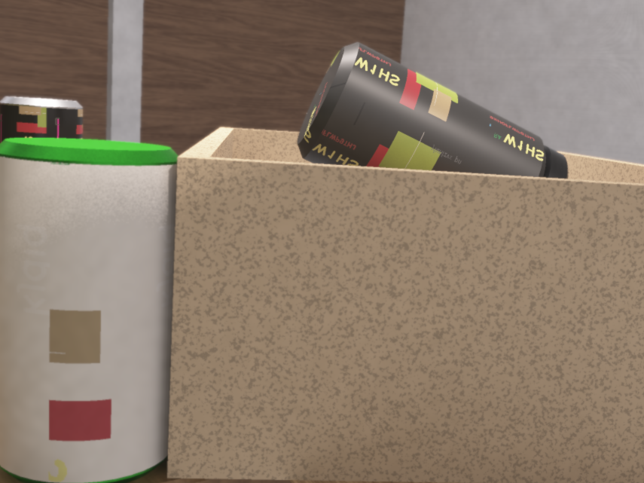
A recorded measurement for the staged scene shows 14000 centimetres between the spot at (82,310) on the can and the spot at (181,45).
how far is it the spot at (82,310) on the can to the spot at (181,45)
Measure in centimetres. Roughly 366.3 centimetres. The 14000 centimetres figure must have the wrong number or unit.
